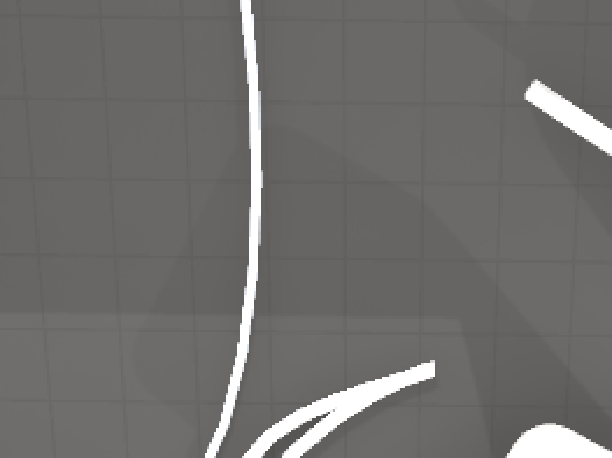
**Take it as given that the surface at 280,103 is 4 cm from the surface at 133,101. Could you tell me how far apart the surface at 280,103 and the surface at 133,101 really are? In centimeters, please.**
4 cm

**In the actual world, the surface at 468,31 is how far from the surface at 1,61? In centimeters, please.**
12.7 cm

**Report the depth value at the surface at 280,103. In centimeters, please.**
25.1 cm

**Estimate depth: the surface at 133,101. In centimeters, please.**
25.6 cm

